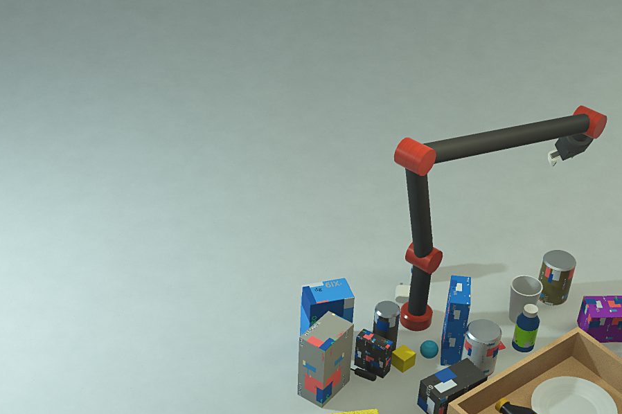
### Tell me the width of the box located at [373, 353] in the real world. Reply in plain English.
It measures about 0.08 meters.

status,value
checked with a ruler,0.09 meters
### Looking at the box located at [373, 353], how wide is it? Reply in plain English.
0.09 meters

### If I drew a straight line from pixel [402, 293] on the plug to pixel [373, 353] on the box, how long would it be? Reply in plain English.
It comes to 0.27 meters.

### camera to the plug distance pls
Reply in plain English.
It's 2.69 meters away.

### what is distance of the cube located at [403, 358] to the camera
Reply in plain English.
It's 2.5 meters away.

